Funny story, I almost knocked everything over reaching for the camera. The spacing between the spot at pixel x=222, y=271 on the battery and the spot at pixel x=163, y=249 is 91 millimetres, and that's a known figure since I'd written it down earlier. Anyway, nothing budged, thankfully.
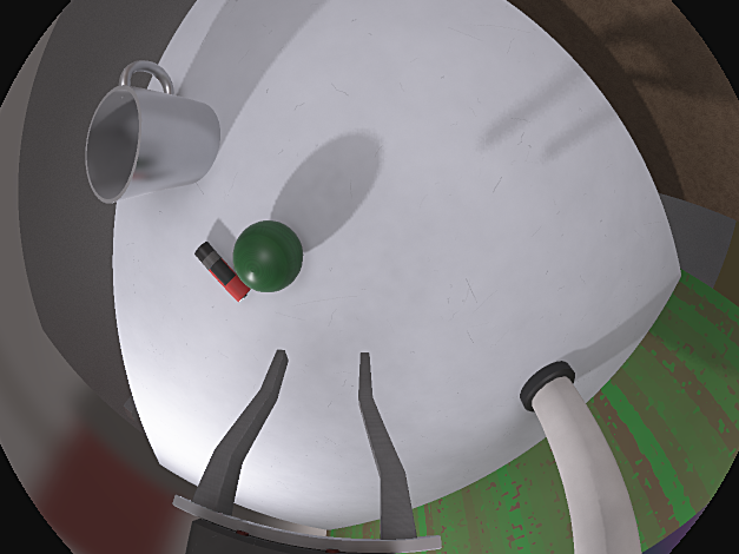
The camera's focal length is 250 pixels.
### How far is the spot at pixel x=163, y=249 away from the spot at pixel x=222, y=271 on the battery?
91 millimetres.

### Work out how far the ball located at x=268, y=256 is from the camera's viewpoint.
Approx. 151 millimetres.

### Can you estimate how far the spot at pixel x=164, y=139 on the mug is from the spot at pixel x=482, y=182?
Approx. 225 millimetres.

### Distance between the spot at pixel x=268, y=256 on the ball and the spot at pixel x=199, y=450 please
Approx. 590 millimetres.

